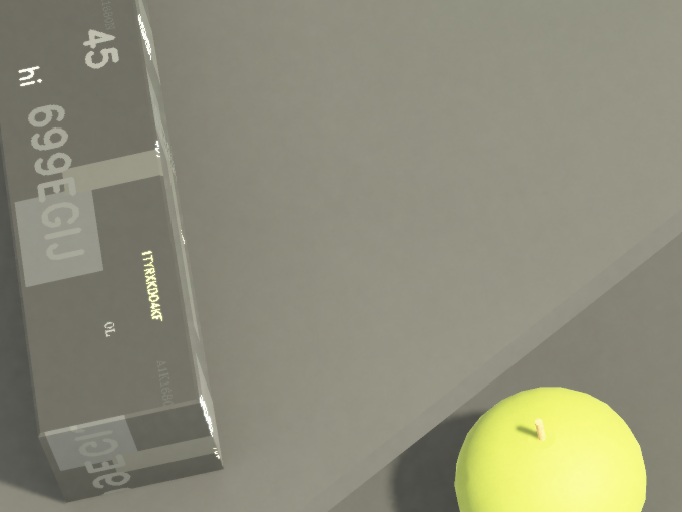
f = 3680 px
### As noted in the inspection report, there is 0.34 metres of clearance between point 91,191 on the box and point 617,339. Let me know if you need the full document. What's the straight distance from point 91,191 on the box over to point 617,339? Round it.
0.34 metres

